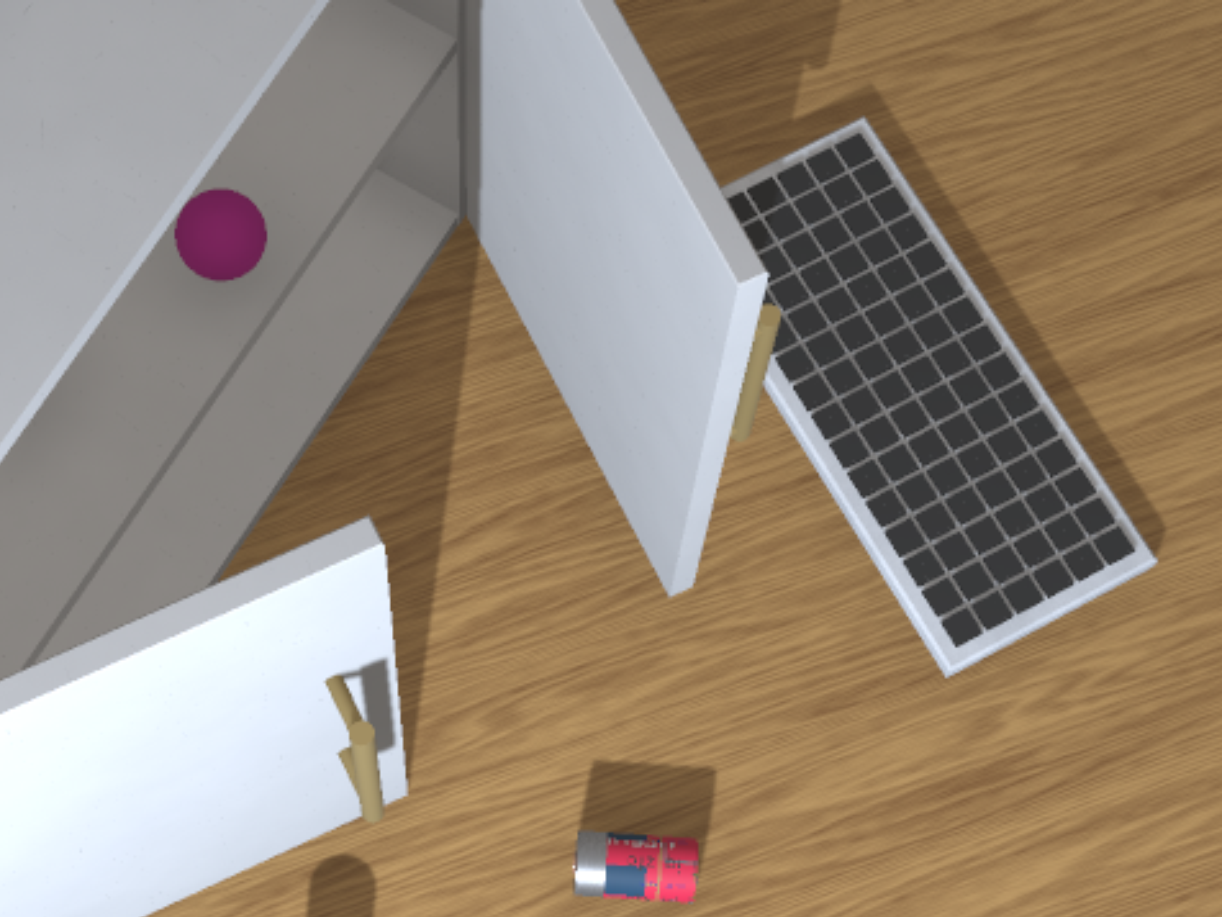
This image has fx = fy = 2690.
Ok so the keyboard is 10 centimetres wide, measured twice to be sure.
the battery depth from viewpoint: 103 centimetres
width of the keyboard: 10 centimetres
